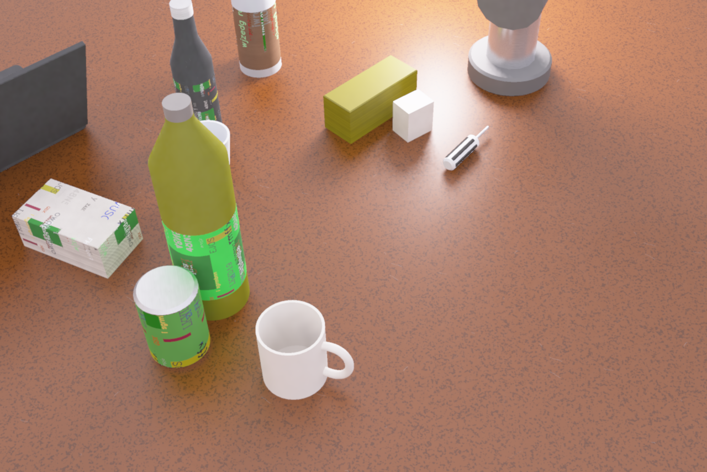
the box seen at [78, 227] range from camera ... 1149 mm
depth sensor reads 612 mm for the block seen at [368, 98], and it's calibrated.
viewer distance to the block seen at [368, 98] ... 612 mm
